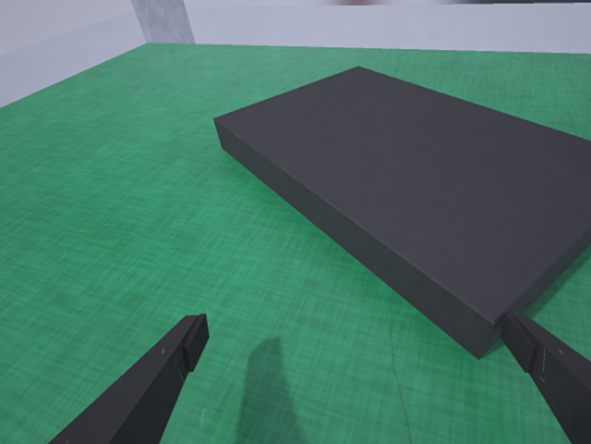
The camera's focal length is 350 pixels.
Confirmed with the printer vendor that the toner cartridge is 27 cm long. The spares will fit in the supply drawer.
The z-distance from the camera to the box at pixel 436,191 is 17.2 cm.
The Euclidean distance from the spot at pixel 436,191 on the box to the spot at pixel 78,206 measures 22.8 cm.
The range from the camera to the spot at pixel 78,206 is 24.9 cm.
